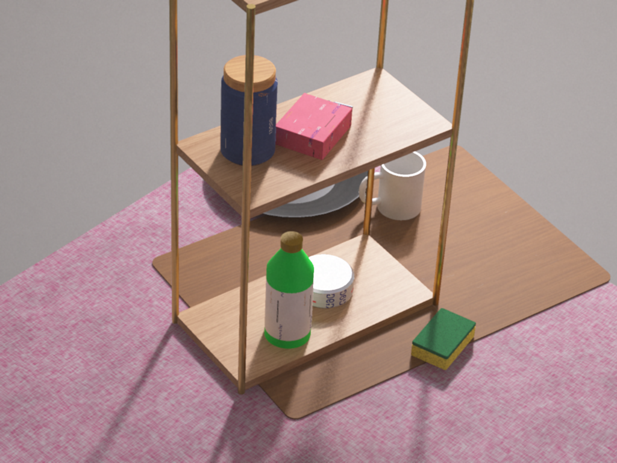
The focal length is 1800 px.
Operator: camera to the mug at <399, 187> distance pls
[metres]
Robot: It's 2.72 meters away.
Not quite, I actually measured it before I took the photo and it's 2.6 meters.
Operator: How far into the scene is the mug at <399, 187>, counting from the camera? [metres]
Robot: Using the given value, 2.6 meters.
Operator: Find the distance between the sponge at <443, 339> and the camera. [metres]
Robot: 2.41 meters from the camera.
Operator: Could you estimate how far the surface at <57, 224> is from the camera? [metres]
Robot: Depth: 3.58 meters.
